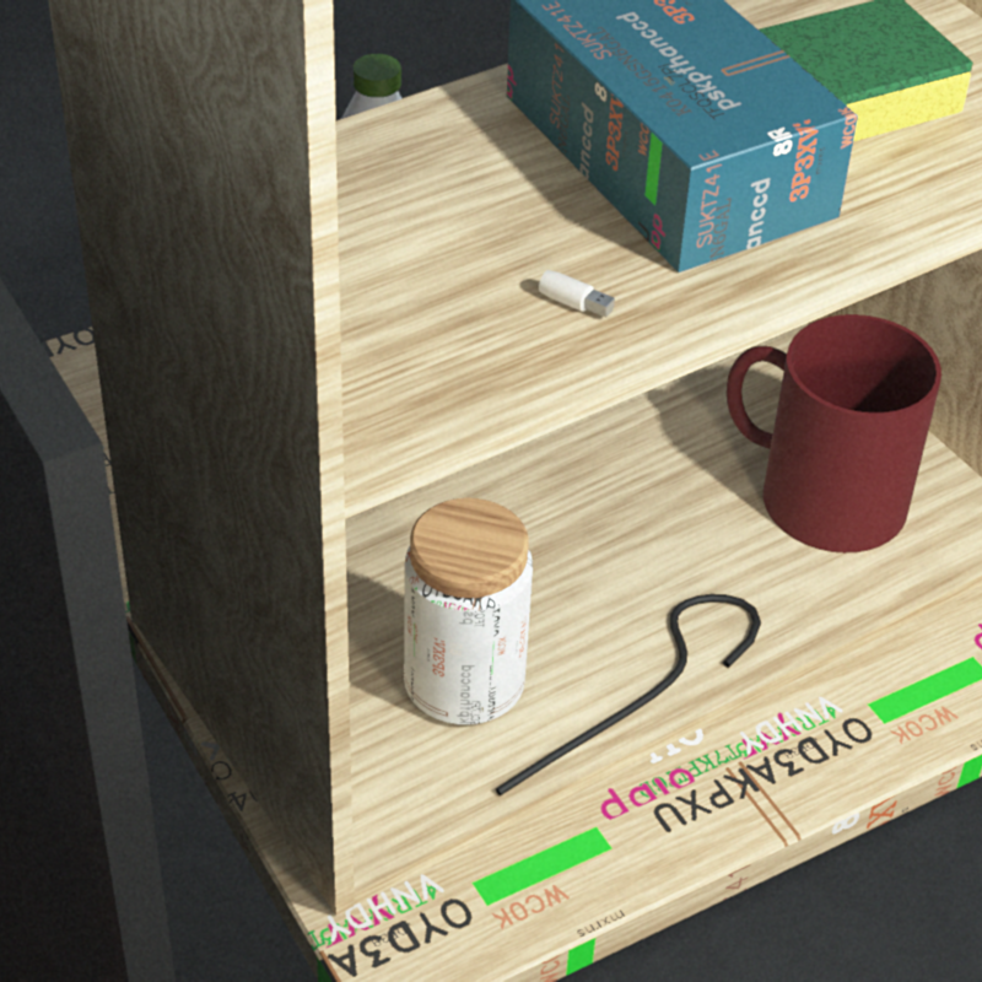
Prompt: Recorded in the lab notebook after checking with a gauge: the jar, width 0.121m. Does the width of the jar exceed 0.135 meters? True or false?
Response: False

